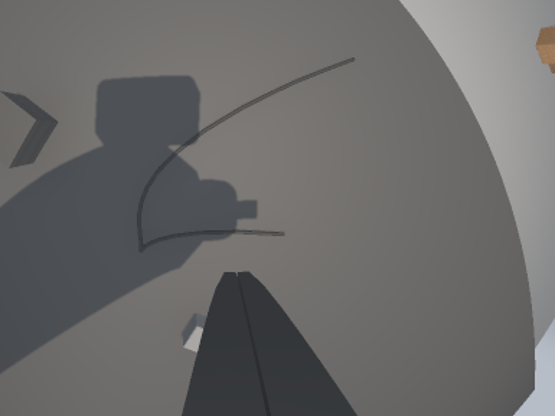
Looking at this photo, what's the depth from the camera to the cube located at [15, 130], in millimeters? 131 millimetres from the camera.
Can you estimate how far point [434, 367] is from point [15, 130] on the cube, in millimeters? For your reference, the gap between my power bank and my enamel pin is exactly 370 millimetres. They're about 534 millimetres apart.
